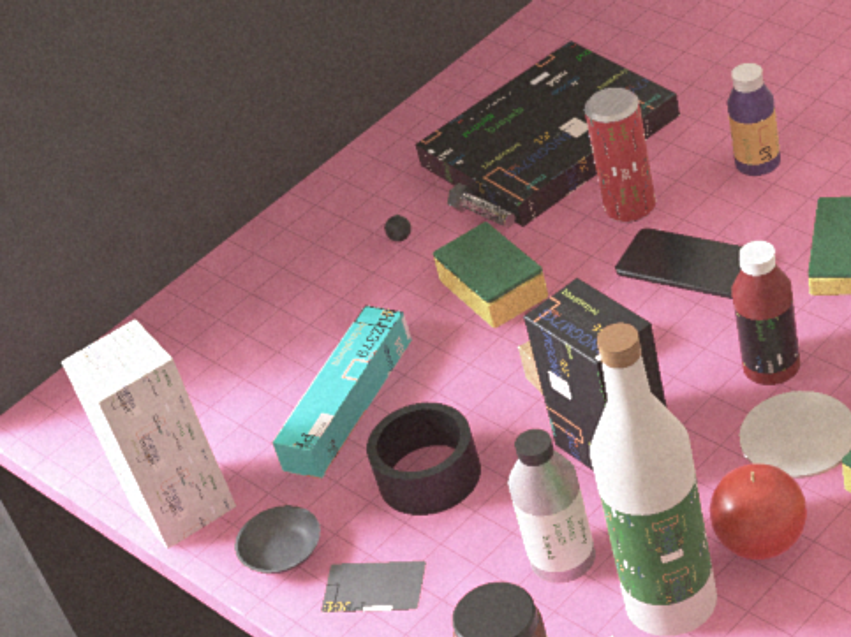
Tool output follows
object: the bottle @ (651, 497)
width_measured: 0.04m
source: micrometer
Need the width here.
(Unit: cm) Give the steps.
Real size ≈ 4.0 cm (from the question)
Answer: 4.0 cm
